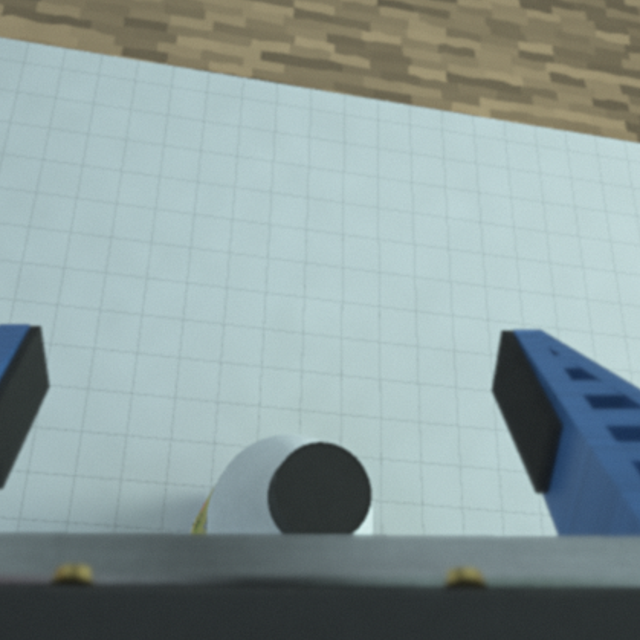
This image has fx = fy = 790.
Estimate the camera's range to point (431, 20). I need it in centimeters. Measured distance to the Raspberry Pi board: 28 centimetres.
162.8
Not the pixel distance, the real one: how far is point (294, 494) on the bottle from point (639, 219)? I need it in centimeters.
35.8
